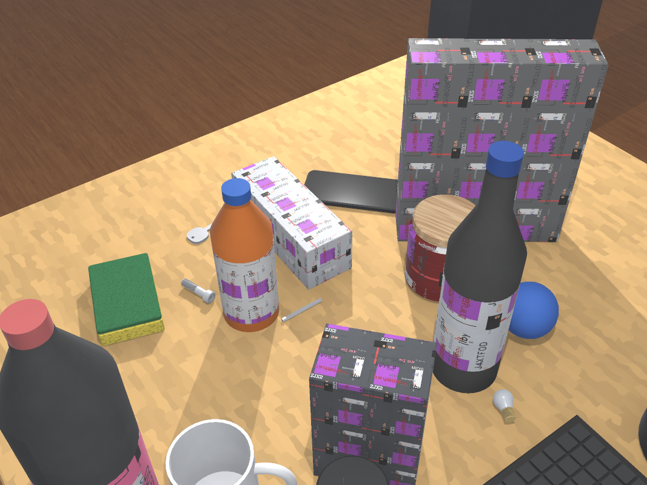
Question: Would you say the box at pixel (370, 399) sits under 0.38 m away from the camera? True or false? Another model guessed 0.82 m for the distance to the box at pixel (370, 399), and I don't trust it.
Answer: false

